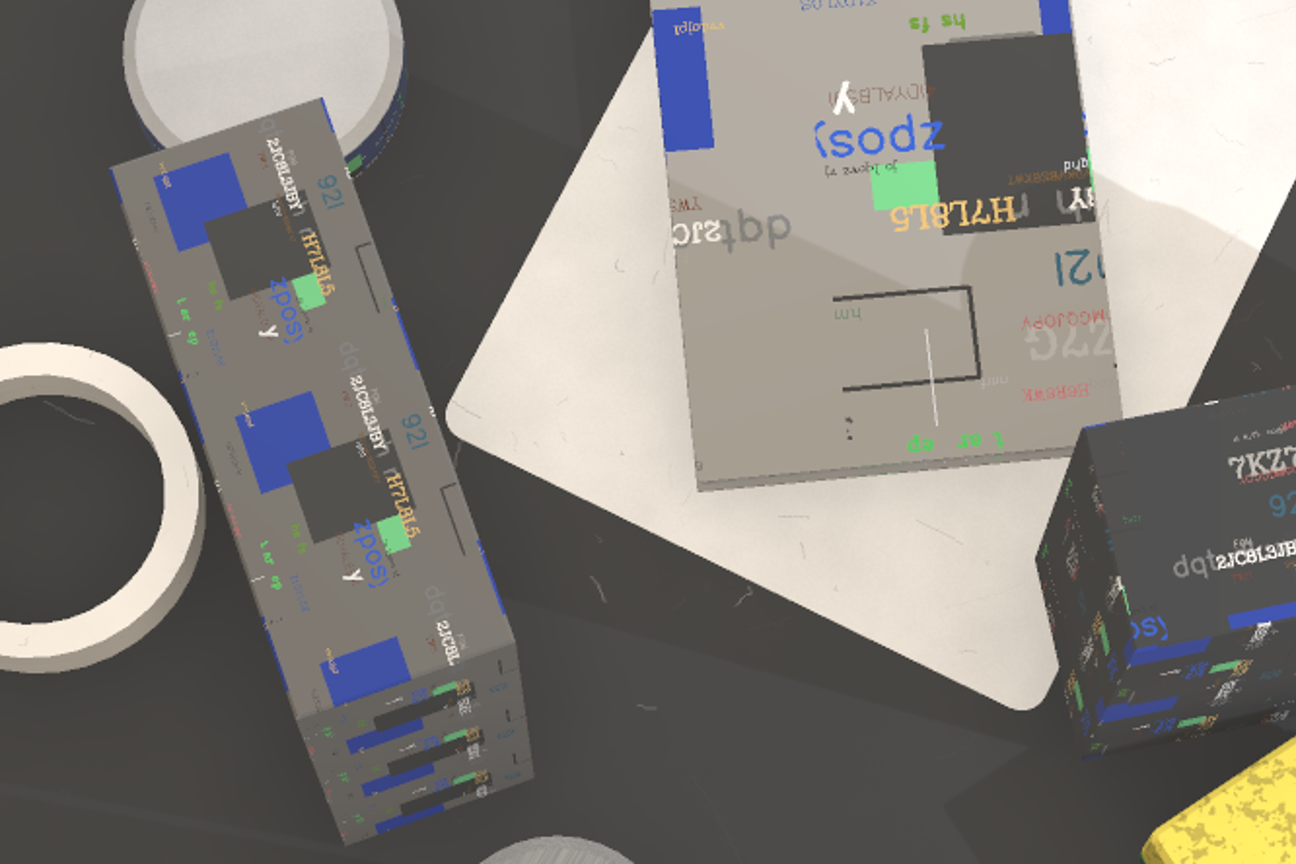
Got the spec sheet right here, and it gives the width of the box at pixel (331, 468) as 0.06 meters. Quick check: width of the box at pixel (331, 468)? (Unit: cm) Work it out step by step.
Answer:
Actual size ≈ 6.0 cm (your figure)
No estimate is needed, so the answer is 6.0 cm.
